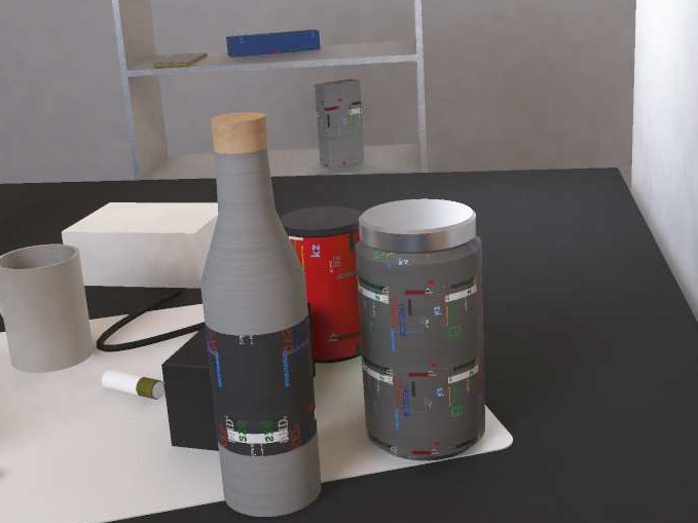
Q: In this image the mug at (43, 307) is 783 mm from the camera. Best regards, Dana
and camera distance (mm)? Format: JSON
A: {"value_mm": 783}
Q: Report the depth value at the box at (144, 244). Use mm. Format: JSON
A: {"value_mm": 967}
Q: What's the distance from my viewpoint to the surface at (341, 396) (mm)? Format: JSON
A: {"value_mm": 728}
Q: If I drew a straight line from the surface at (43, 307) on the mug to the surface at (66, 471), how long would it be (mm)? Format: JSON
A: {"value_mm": 177}
